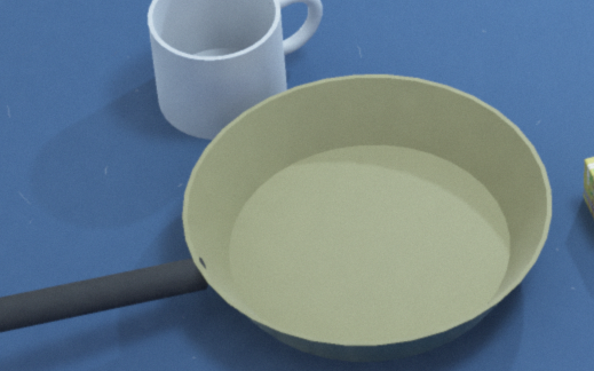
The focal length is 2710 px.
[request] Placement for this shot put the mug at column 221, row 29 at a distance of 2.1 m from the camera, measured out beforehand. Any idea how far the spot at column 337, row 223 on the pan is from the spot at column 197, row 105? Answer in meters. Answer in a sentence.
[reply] A straight line from the spot at column 337, row 223 on the pan to the spot at column 197, row 105 would be 0.14 m long.
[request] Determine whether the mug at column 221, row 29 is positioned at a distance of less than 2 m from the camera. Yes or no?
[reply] no
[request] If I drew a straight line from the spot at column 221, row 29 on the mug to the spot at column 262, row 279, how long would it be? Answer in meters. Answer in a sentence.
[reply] A straight line from the spot at column 221, row 29 on the mug to the spot at column 262, row 279 would be 0.25 m long.
